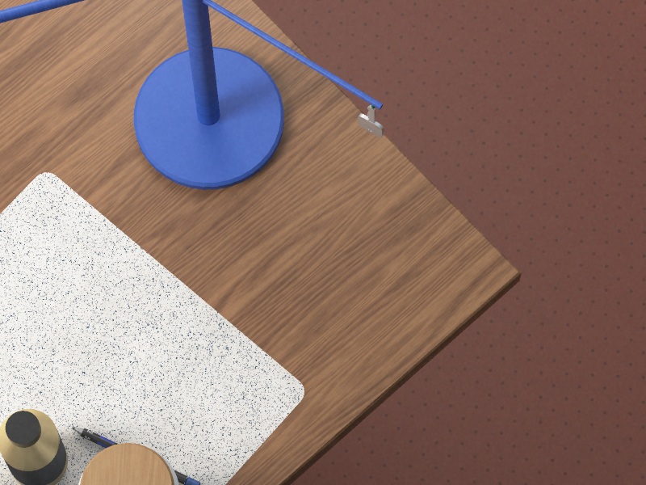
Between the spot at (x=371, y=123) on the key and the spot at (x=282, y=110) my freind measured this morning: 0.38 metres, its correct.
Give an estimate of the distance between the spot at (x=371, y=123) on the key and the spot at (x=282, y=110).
0.38 metres.
